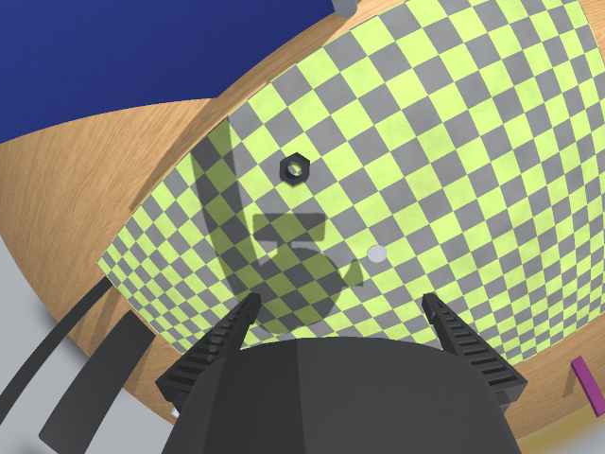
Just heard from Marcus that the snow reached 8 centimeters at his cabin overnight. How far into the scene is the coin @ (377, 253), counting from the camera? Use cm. 28.1
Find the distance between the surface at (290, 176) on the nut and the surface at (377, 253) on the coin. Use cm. 12
